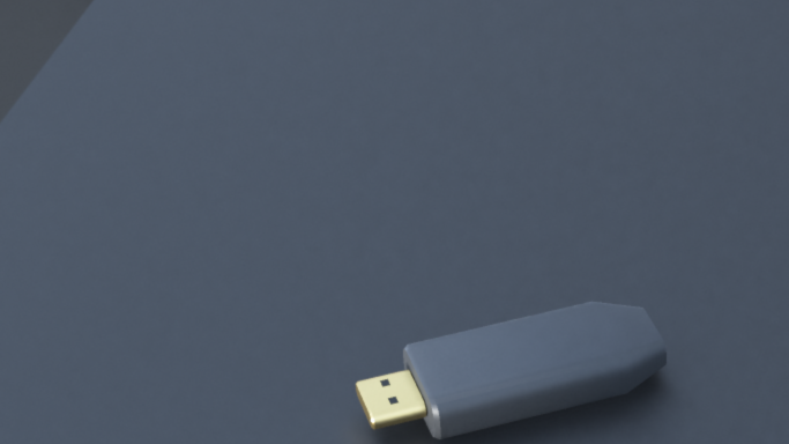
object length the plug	3.8 cm.
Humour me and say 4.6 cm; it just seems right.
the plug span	3.8 cm.
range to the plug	29 cm.
